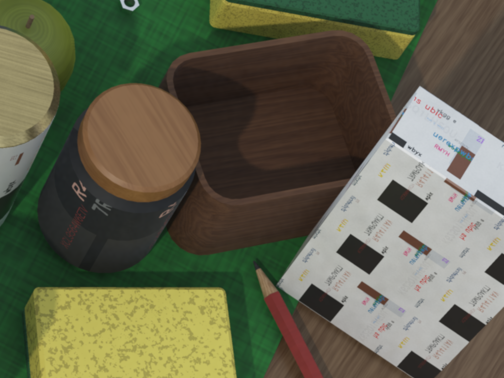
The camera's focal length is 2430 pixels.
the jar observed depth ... 116.8 cm
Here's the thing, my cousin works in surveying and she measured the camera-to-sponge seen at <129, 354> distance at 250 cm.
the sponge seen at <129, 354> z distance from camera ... 250 cm
